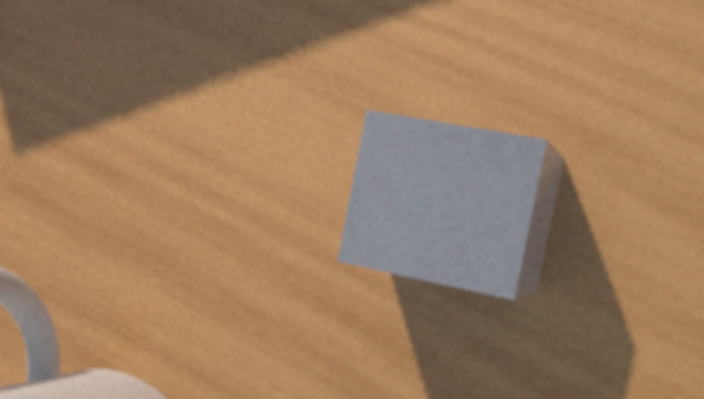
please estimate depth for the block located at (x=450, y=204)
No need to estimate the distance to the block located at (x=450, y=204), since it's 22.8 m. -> It looks closer to 22.8 cm, so I'd double-check that 22.8 m.
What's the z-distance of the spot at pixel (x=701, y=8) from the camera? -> 25.7 cm
